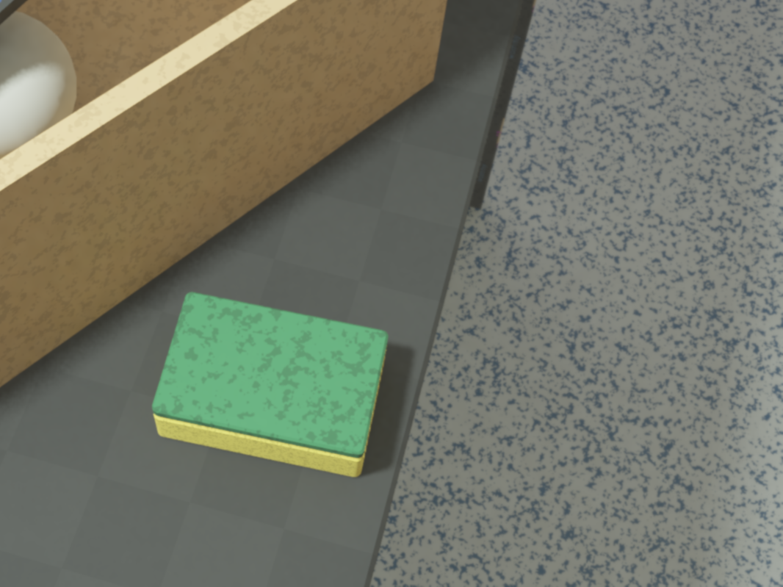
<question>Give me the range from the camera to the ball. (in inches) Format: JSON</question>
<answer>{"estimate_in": 20}</answer>
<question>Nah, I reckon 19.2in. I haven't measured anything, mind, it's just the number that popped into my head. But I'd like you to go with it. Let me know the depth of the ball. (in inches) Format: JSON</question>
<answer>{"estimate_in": 20}</answer>
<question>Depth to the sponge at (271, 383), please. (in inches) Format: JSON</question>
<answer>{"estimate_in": 18.9}</answer>
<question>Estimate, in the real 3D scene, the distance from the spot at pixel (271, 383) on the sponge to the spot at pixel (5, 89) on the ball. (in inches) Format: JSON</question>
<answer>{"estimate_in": 6.7}</answer>
